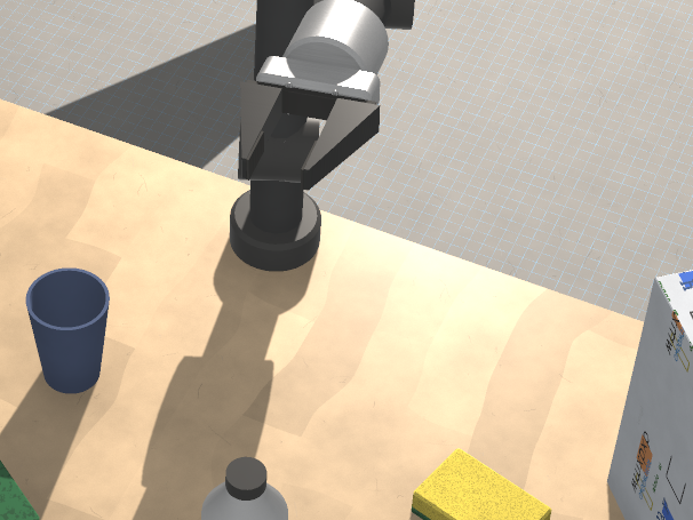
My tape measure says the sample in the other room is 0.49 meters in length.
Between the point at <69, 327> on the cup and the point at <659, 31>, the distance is 1.74 meters.
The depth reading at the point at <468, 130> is 3.17 meters.
